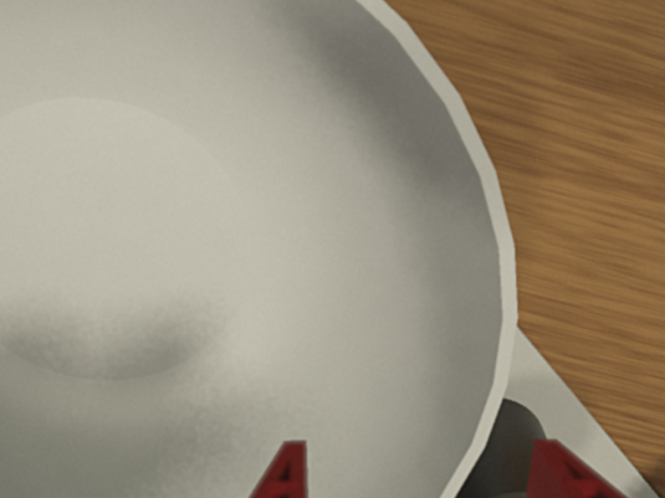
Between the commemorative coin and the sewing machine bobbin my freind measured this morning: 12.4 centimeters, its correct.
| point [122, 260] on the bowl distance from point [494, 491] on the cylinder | 10.8 centimeters |
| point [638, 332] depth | 25.4 centimeters |
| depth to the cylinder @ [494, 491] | 22.4 centimeters |
